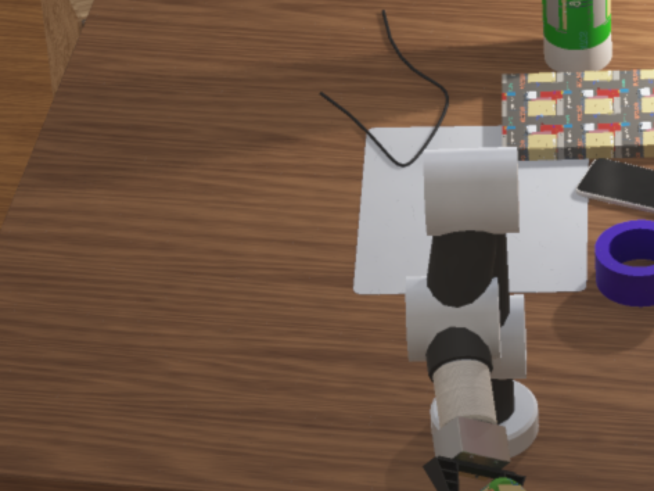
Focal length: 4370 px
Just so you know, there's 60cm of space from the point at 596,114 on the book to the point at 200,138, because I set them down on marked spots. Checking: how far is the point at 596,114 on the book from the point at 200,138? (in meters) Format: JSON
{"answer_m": 0.6}

